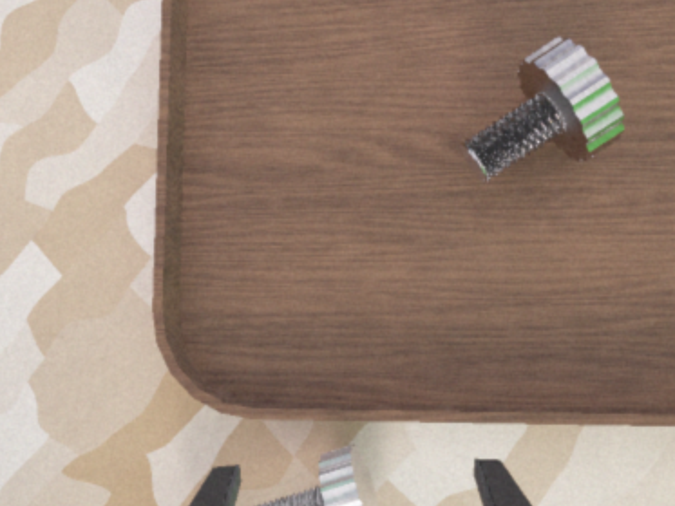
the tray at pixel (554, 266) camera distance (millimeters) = 268
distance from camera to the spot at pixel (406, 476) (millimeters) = 272
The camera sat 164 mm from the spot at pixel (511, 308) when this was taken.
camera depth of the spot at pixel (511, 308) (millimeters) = 164
